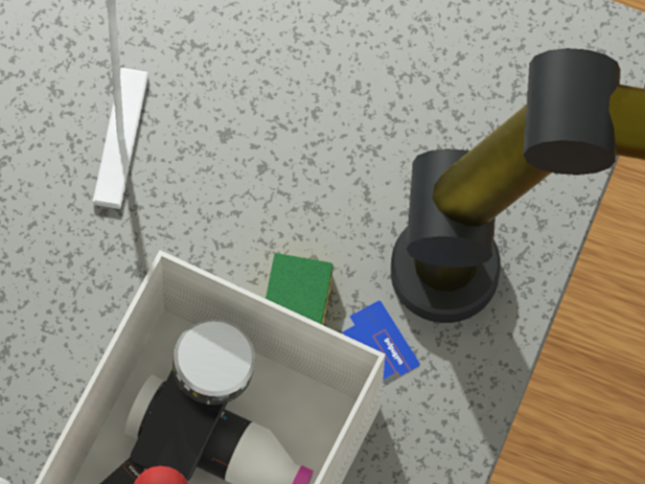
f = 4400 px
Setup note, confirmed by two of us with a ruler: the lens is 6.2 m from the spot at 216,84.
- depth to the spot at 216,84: 6.2 m
